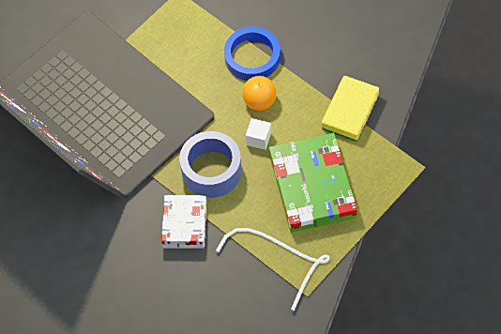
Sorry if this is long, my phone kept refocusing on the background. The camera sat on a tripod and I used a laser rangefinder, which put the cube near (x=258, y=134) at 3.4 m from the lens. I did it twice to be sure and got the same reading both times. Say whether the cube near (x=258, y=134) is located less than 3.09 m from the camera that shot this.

No.

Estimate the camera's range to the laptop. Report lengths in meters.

3.47

